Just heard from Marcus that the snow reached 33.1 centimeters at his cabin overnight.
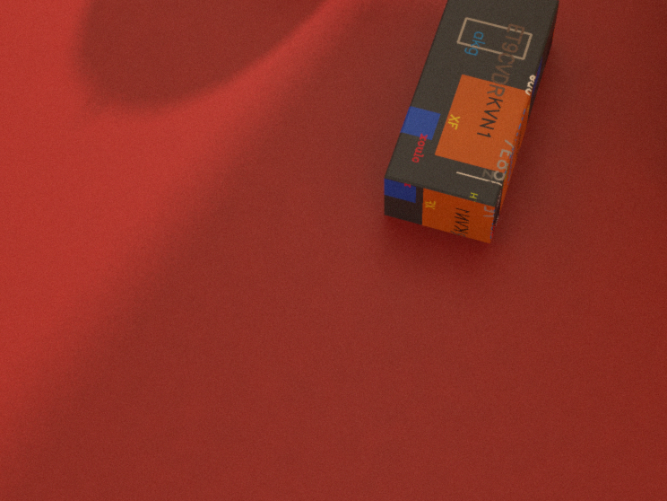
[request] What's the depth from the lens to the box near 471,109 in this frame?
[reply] The distance between the lens and the box near 471,109 is 55.1 centimeters.
